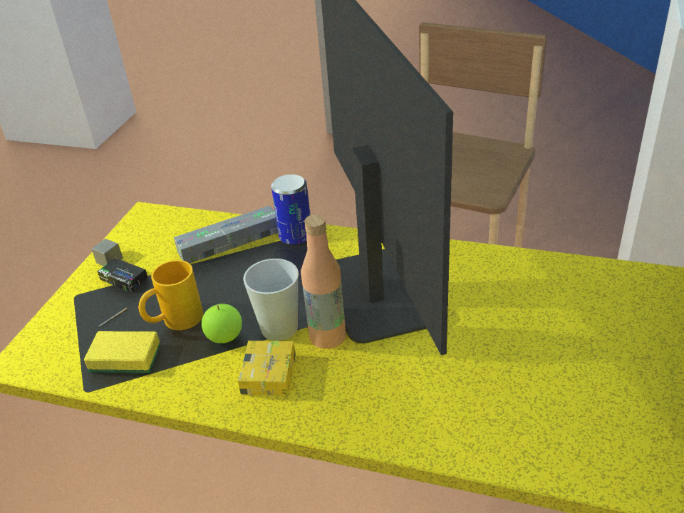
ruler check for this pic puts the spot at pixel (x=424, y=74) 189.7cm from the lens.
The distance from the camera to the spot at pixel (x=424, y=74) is 189.7cm.
